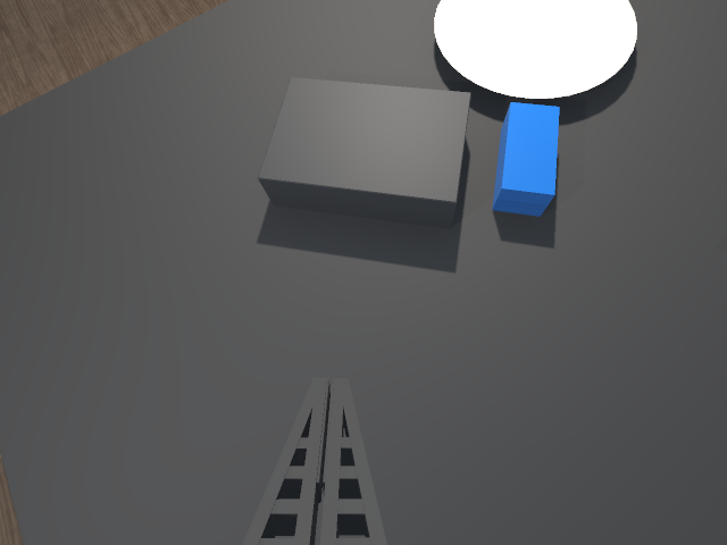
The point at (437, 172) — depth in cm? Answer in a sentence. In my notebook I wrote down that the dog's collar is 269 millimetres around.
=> The point at (437, 172) has a depth from the camera of 33.1 centimetres.
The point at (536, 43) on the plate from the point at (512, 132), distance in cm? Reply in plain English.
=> Straight-line distance, the point at (536, 43) on the plate to the point at (512, 132): 15 centimetres.
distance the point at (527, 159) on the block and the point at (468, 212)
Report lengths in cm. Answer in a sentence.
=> The vector from the point at (527, 159) on the block to the point at (468, 212) has a length of 6.5 centimetres.
